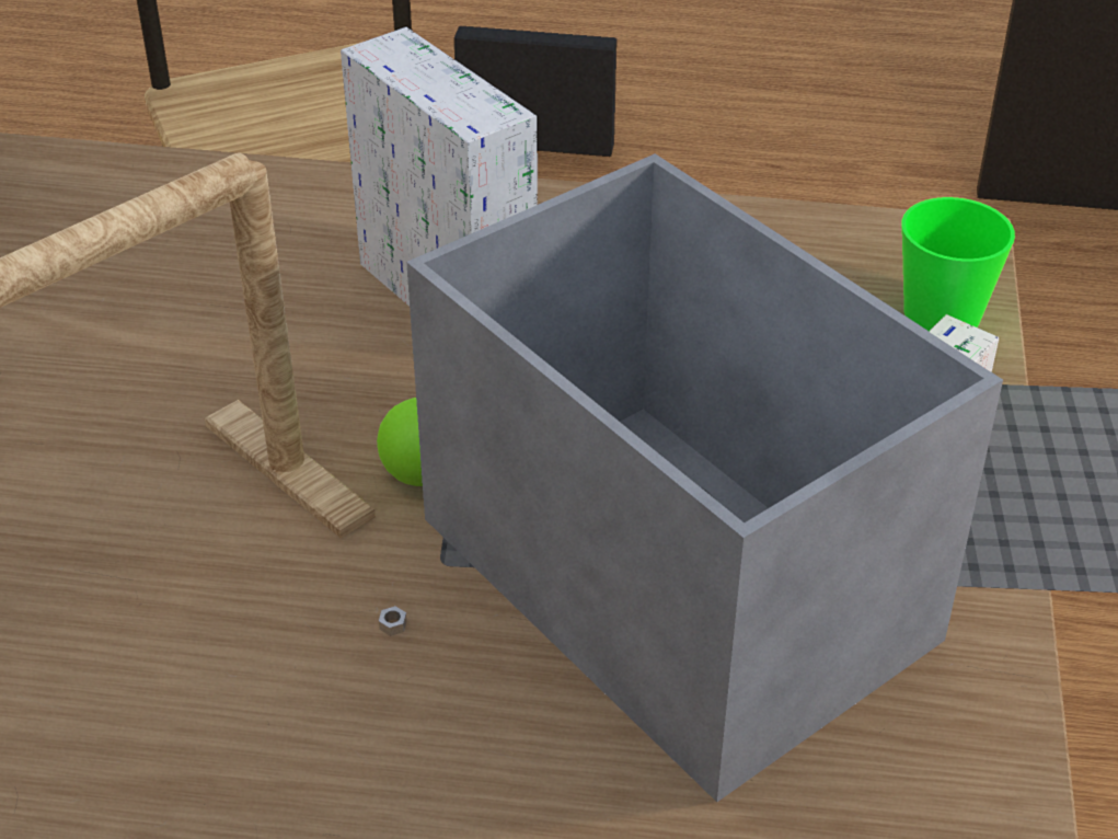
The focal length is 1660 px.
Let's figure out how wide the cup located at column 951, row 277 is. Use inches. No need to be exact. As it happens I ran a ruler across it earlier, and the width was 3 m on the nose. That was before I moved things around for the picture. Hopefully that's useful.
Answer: That 3 m doesn't fit this picture. I'd estimate 3 in.
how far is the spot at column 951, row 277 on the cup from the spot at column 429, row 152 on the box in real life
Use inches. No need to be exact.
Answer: Approx. 16 in.
